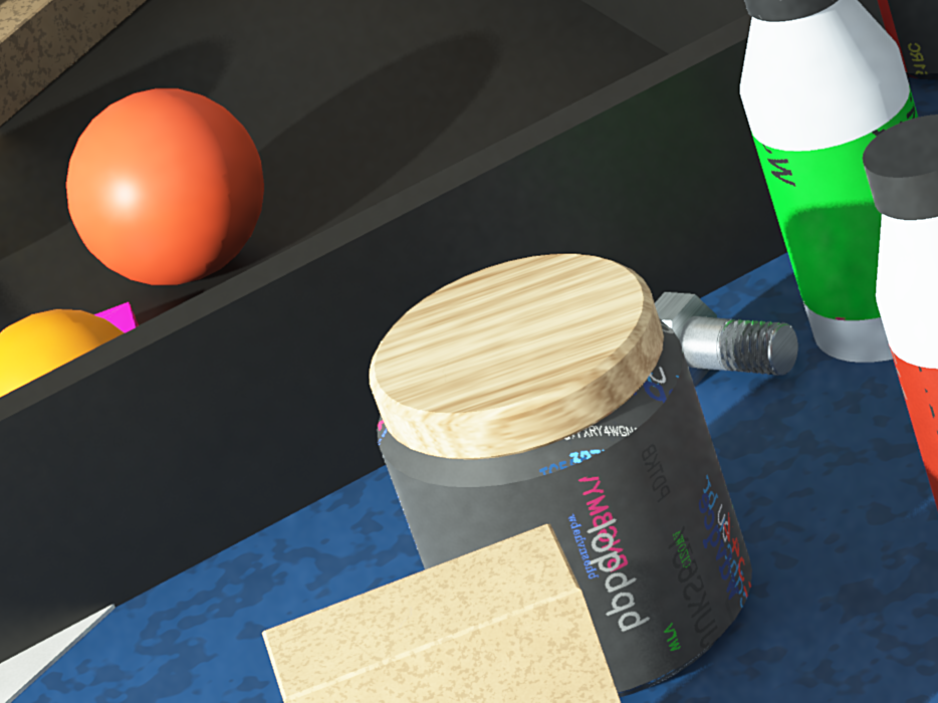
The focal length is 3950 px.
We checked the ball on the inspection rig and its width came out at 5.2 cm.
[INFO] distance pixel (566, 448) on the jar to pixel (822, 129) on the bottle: 12.6 cm.
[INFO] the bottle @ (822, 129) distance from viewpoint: 90.3 cm.
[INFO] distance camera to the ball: 103.9 cm.
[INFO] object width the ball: 5.2 cm.
